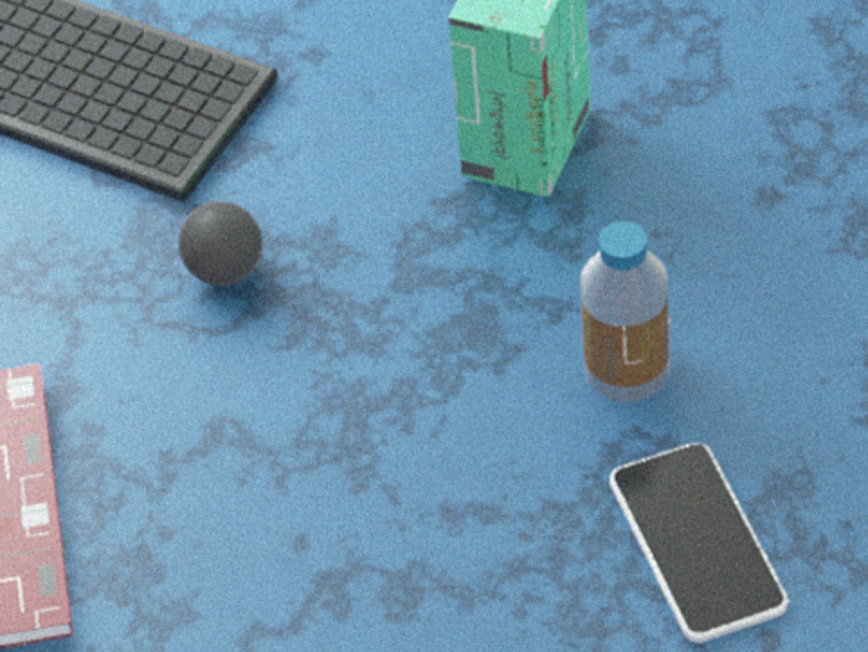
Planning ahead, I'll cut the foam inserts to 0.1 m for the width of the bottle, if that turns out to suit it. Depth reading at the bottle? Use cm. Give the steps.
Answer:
True span: about 5.4 cm
Edge pixels: (583, 312), (667, 310)
Apparent span = sqrt((667 - 583)^2 + (312 - 310)^2) = 84 px
Focal length: about 3420 px
Depth = focal length * true span / apparent span = 3420 * 5.4 / 84 = 219.9 cm
